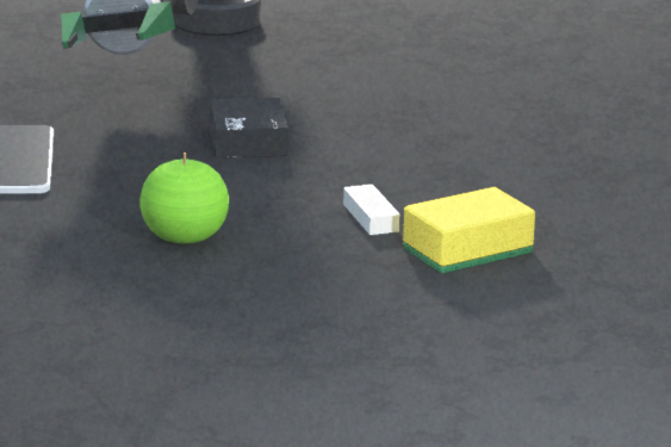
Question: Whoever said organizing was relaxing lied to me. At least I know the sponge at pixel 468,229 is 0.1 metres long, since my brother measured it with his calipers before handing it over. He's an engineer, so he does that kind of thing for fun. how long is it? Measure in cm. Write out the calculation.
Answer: Real size = 10.0 cm (as stated)
No estimate is needed, so the answer is 10.0 cm.
